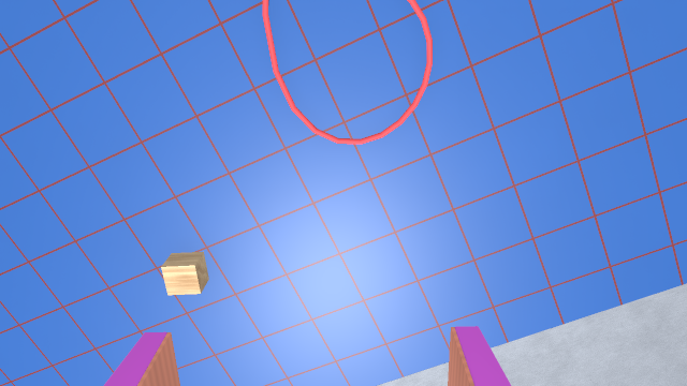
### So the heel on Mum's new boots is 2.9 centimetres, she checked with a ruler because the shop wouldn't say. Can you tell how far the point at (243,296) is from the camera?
30.9 centimetres

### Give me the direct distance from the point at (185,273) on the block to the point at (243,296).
4.2 centimetres

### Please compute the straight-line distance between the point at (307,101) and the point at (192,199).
9 centimetres

